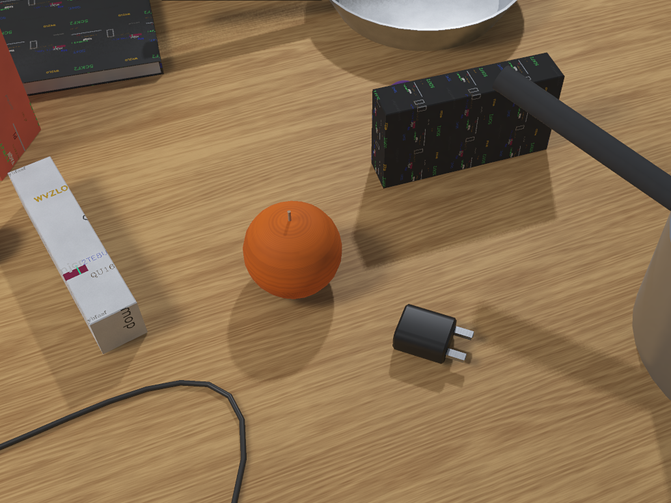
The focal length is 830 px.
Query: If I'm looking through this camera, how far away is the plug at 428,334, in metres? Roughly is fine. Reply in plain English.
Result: It's roughly 0.64 m from the lens.
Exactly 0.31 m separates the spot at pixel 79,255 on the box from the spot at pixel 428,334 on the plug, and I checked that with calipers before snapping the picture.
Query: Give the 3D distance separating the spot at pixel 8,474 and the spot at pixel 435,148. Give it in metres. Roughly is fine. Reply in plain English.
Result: It comes to 0.47 m.
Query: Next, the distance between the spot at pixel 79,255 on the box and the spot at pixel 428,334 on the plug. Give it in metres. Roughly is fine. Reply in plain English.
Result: It's 0.31 m.
